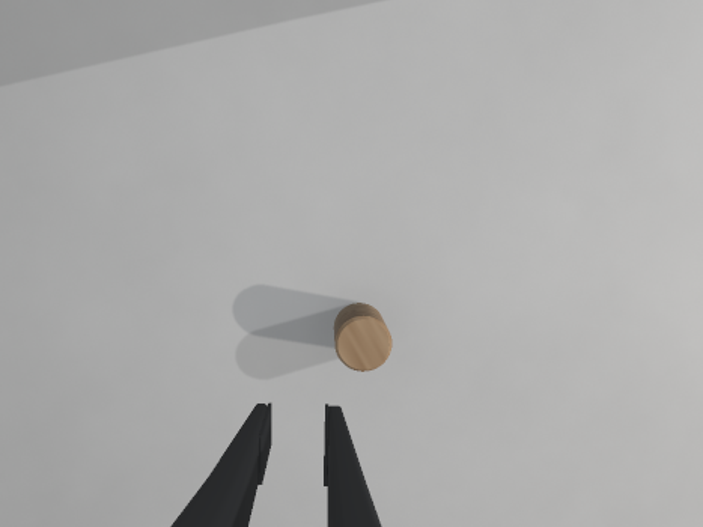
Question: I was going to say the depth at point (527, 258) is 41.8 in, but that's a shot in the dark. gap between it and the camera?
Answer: Somewhere near 8.5 in.

